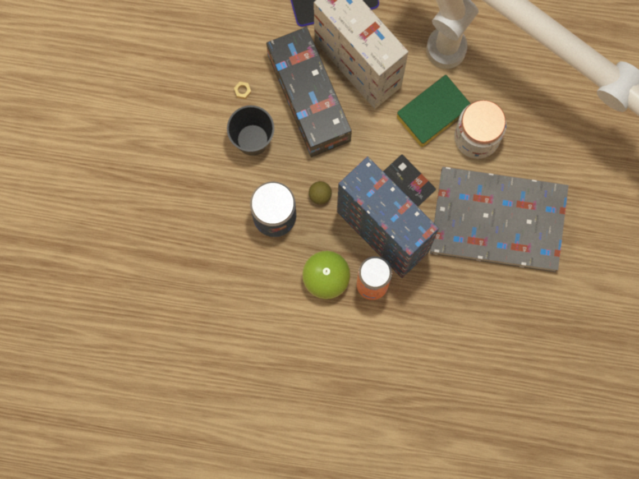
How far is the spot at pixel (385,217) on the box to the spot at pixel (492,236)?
0.9 feet.
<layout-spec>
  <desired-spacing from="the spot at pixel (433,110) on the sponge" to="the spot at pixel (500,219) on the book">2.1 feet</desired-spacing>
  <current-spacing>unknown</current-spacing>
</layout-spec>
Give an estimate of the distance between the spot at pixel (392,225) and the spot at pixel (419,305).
0.8 feet.
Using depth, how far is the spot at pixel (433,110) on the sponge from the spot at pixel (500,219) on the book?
0.7 feet.
